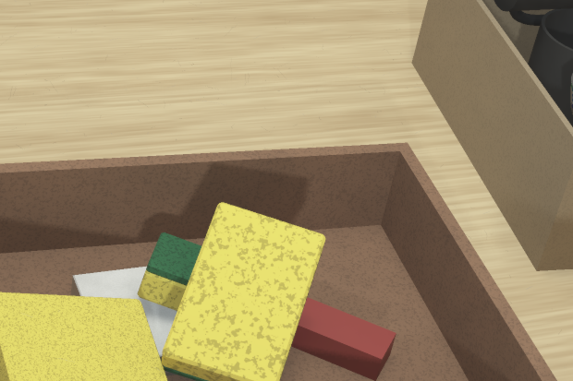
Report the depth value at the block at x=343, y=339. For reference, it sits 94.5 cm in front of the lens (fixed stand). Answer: 94.5 cm
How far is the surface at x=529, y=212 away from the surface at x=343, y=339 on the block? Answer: approximately 22.7 cm
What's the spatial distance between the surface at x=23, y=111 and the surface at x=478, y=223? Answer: approximately 38.2 cm
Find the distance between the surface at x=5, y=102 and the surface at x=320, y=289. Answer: approximately 32 cm
